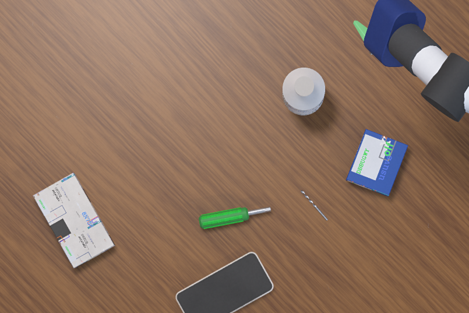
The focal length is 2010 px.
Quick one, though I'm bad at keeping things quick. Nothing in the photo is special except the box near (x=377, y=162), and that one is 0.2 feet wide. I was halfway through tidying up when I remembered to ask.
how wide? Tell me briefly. According to the information above, 0.2 feet.
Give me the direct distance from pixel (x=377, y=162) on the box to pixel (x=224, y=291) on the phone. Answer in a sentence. I get 0.9 feet.
